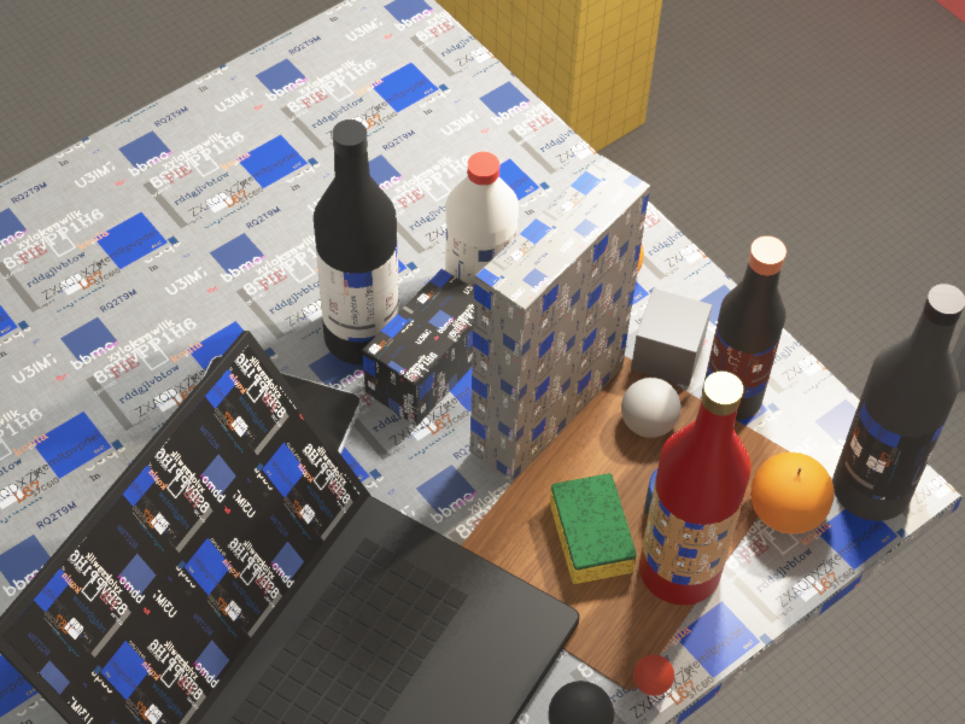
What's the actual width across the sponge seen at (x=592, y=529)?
0.06 meters
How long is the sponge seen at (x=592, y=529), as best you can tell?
0.09 meters
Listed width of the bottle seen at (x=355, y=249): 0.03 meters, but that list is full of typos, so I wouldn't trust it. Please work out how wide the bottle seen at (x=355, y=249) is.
0.07 meters
